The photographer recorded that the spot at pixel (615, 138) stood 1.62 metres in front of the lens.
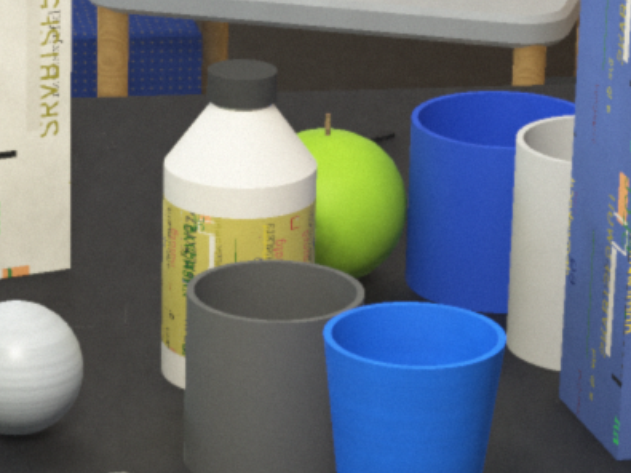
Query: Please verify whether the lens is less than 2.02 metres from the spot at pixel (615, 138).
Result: yes
